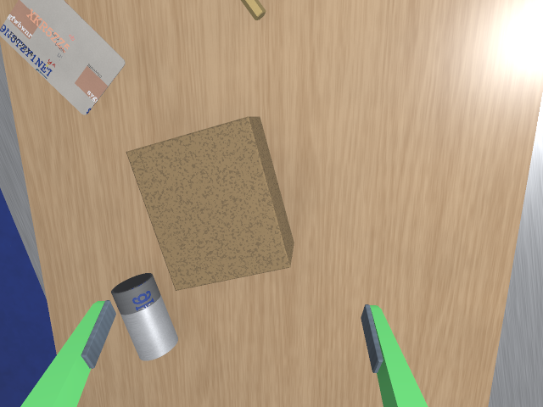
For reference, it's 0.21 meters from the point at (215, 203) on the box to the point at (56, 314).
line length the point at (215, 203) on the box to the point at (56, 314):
0.21 meters
